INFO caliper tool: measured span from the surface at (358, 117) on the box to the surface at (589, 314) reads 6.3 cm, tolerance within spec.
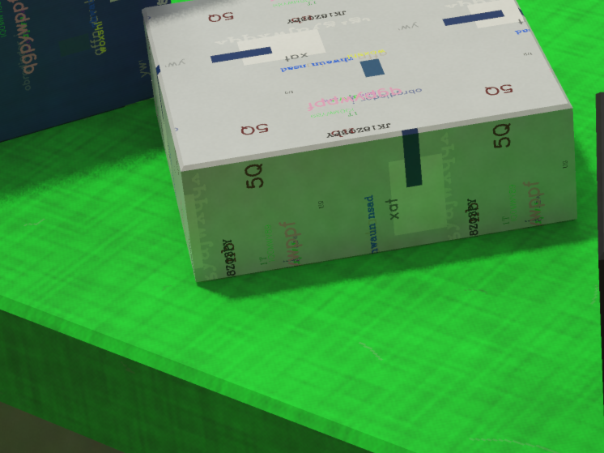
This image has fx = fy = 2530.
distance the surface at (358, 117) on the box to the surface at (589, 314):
6.3 cm
